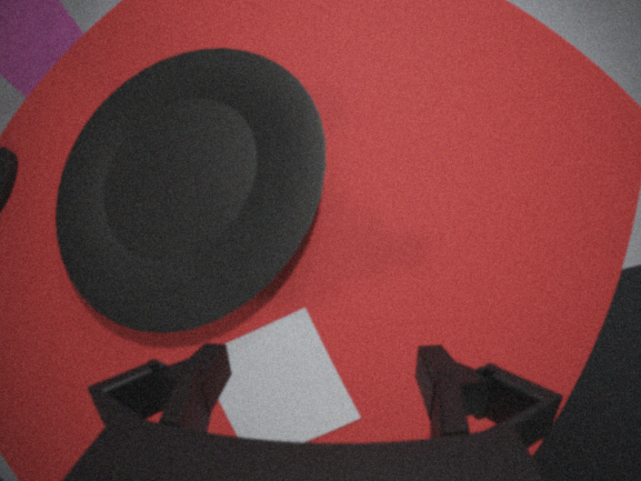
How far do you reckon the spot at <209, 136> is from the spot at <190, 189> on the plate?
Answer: 4.8 centimetres
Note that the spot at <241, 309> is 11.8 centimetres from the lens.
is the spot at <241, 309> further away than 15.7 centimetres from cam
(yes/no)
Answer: No
